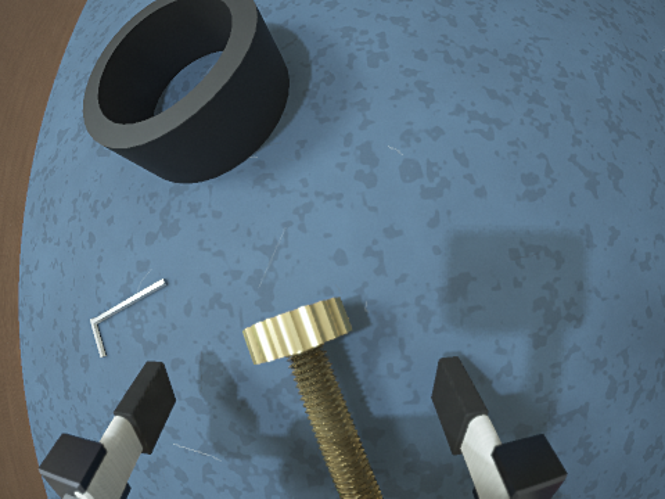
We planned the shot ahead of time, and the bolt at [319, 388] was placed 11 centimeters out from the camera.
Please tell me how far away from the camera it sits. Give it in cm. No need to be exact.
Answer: 11 centimeters
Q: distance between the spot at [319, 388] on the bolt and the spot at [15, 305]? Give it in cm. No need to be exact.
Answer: roughly 165 centimeters
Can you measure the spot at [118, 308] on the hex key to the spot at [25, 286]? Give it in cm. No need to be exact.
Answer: roughly 11 centimeters
